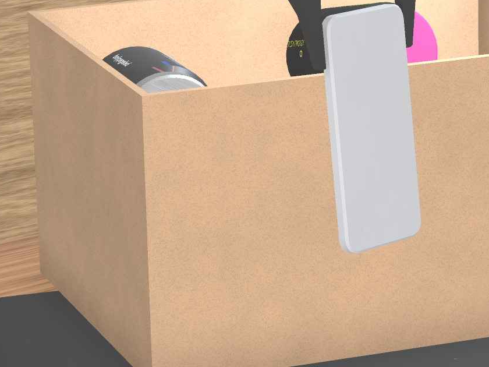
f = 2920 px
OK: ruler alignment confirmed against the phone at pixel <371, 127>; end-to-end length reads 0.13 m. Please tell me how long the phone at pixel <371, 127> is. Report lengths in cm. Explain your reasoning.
Actual size: about 13.0 cm (given)
There's nothing to calculate: the length is 13.0 cm.
